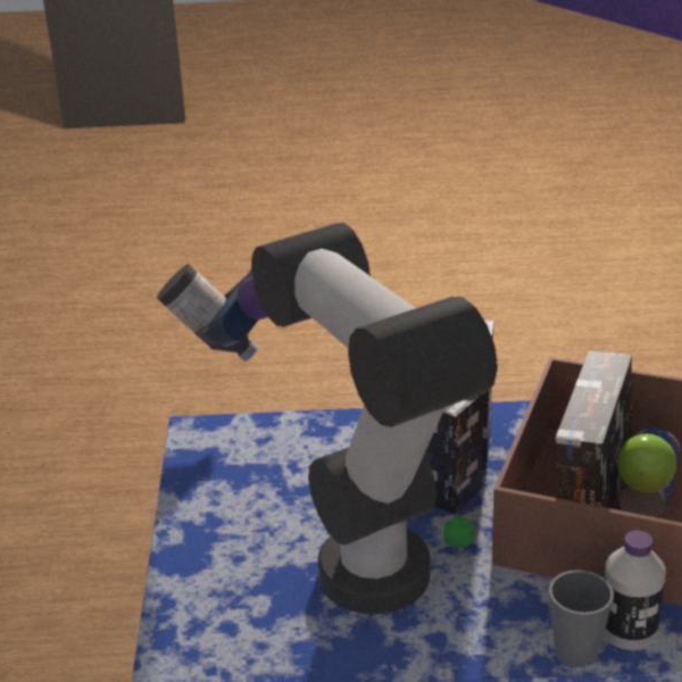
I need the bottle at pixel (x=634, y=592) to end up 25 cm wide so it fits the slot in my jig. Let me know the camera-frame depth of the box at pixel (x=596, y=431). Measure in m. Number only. 1.6
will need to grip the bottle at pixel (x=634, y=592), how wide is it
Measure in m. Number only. 0.06
